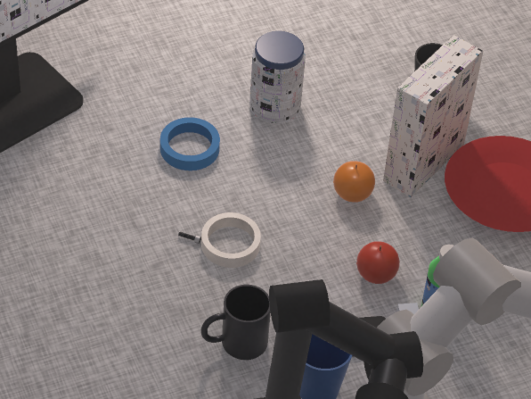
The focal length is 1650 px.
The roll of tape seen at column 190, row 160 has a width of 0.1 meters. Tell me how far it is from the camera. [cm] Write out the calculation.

Real size = 10.0 cm (from the question)
Edges: (160, 143), (219, 143)
Apparent size = 219 − 160 = 59 px
Depth = focal length × real size ÷ apparent size = 1650 × 10.0 ÷ 59 = 279.7 cm
